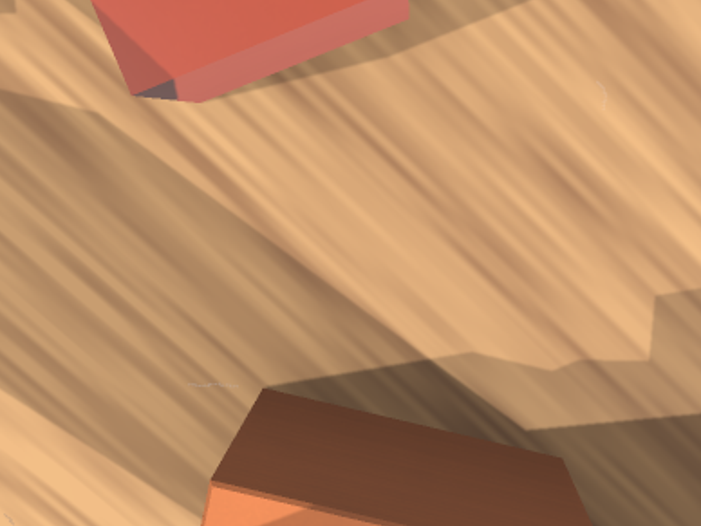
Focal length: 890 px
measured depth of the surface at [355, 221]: 177mm
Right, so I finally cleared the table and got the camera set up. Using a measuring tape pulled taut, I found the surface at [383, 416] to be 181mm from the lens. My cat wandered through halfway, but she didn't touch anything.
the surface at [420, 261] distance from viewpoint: 177mm
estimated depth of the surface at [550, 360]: 178mm
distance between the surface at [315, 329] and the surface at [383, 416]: 23mm
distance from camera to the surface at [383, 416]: 181mm
